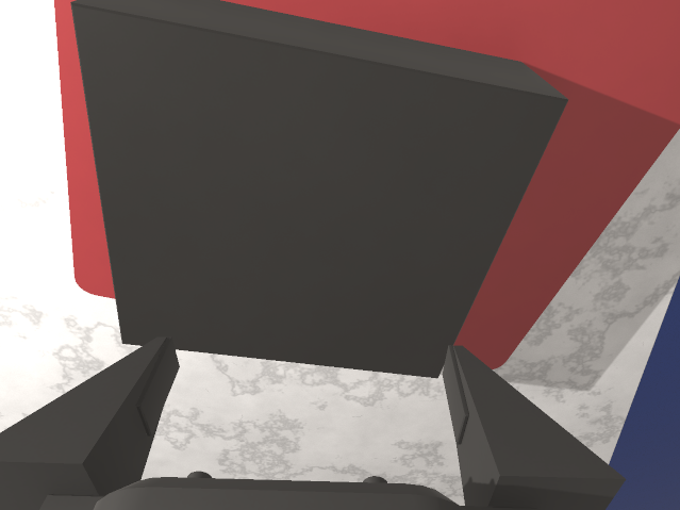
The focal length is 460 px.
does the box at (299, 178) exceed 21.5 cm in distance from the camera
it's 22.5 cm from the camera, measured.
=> yep
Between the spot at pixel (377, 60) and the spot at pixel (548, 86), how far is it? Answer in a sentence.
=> I get 8.5 cm.
